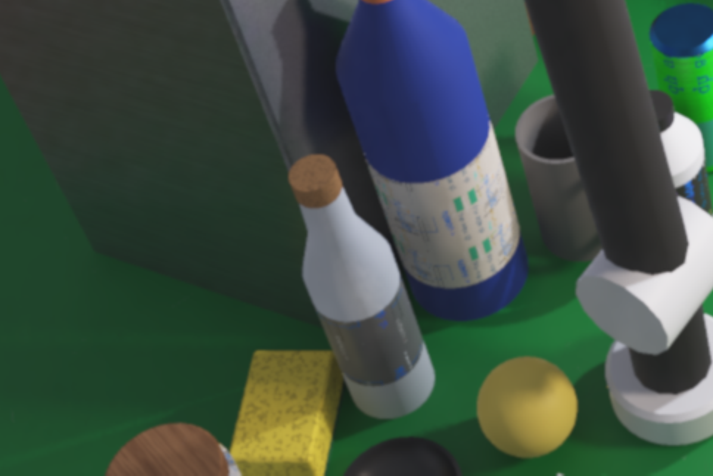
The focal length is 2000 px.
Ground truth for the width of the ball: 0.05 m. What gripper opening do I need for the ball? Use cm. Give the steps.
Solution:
Actual span = 5.0 cm (as stated)
Answer: 5.0 cm
